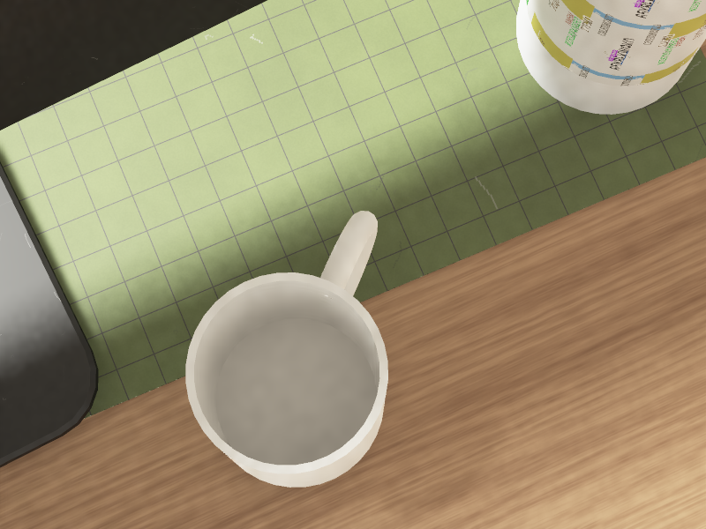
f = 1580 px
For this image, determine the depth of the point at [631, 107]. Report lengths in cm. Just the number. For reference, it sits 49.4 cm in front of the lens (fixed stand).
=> 49.4
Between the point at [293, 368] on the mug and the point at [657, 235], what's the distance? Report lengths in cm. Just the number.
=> 12
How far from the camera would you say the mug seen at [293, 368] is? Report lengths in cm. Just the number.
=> 48.1
